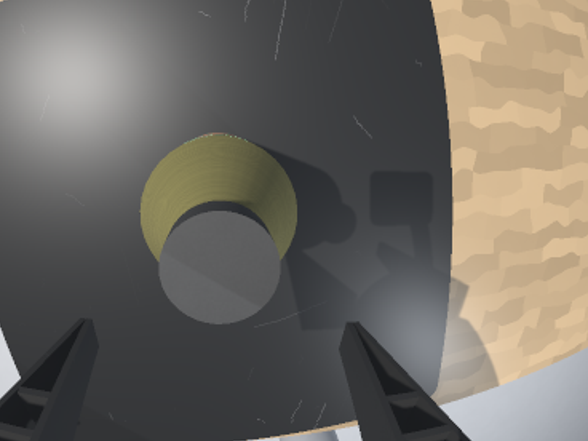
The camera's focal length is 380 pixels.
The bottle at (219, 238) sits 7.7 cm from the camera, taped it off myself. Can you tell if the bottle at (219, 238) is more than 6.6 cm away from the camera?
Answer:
Yes
